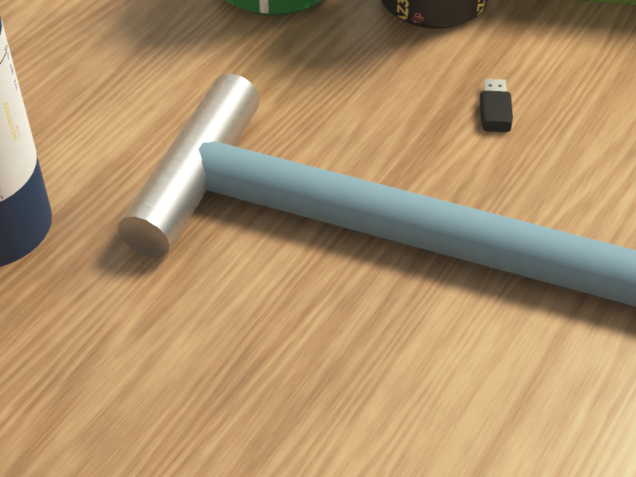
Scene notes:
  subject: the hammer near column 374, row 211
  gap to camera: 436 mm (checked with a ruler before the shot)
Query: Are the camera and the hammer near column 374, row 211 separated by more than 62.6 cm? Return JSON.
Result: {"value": false}
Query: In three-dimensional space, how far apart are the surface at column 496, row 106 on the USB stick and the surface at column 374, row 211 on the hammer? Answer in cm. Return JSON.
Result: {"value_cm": 9.5}
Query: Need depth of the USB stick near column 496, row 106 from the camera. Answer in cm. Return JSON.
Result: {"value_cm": 49.5}
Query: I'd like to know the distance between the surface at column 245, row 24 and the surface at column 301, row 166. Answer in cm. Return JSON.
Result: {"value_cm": 12.8}
